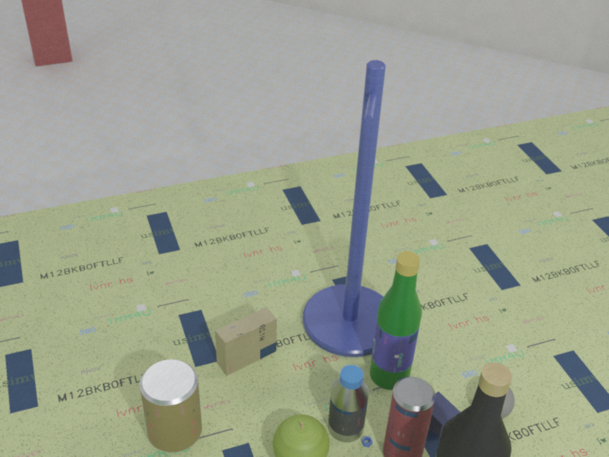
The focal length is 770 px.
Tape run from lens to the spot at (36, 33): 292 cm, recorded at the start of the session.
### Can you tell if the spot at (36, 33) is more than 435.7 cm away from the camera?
Nope

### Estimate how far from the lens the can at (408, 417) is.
76.1 cm

